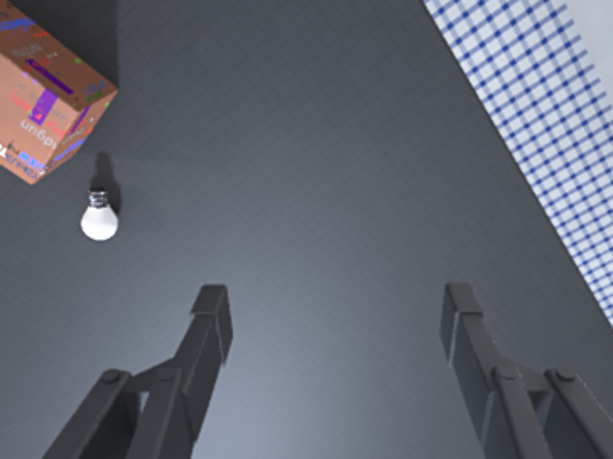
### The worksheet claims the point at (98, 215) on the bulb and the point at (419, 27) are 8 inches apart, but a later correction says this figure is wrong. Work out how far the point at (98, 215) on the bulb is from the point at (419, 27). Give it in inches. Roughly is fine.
10 inches

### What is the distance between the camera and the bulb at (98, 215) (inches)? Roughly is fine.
14 inches

